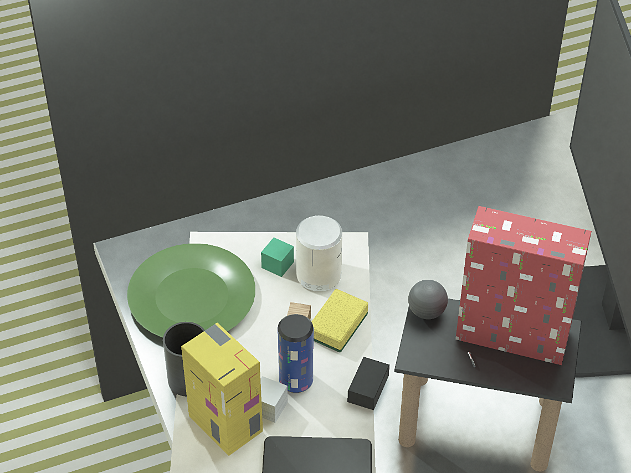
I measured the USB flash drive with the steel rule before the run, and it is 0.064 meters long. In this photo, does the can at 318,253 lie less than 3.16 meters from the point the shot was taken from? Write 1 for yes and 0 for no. 1
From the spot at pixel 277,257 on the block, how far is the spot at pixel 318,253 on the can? 0.1 meters
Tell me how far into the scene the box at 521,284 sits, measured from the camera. It's roughly 1.86 meters from the lens.
